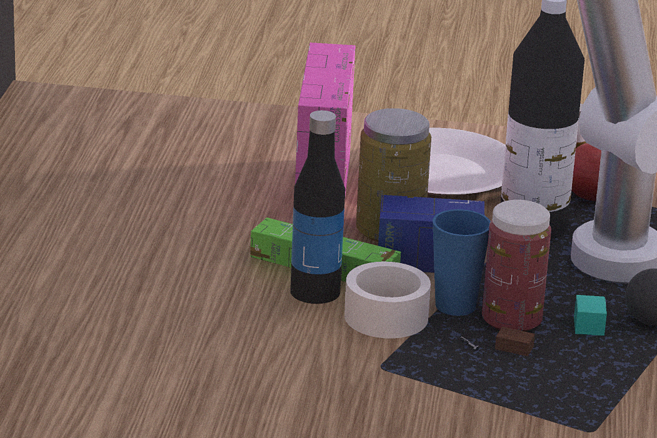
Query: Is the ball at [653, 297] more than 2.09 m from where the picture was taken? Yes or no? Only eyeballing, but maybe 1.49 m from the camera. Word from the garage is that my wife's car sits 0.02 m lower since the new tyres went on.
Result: Yes.
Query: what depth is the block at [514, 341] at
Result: Around 2.45 m.
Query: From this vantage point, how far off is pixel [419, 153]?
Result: Around 2.63 m.
